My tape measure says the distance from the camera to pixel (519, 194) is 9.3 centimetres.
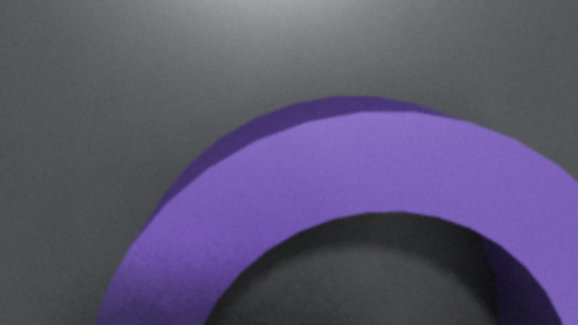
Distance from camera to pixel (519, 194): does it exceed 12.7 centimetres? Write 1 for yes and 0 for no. 0
